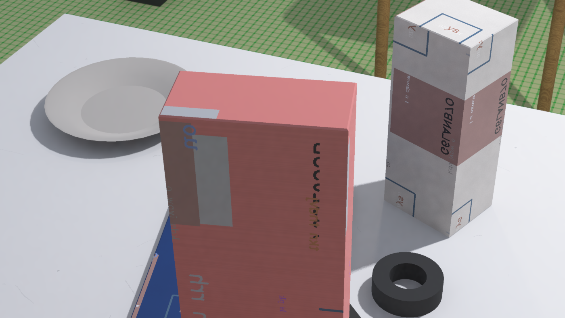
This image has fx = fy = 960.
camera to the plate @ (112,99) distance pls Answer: 108.4 centimeters
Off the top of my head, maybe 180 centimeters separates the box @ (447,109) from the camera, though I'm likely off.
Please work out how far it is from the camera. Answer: 82 centimeters
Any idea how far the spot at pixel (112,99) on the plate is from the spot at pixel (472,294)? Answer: 47.4 centimeters
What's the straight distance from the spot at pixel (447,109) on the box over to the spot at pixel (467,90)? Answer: 3 centimeters
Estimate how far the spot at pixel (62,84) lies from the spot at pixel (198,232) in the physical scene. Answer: 64.7 centimeters
